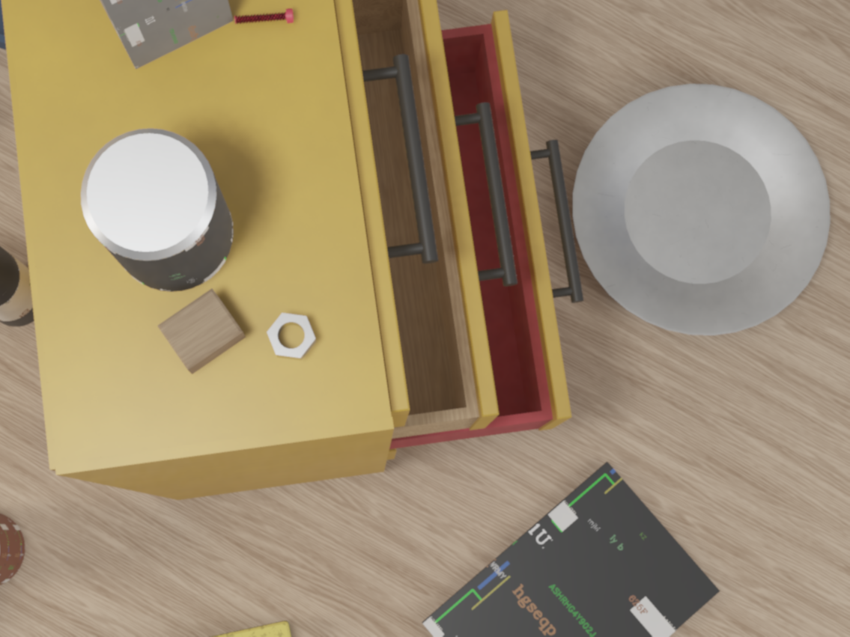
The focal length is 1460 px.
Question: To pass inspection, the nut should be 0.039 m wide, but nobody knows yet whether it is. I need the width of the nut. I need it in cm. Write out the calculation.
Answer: Distance from the camera ≈ 87.8 cm
Endpoints: (272, 344), (311, 329)
Apparent size = √((311 − 272)² + (344 − 329)²) = 42 px
Actual size = distance from the camera × apparent size / focal length = 87.8 × 42 / 1460 = 2.5 cm
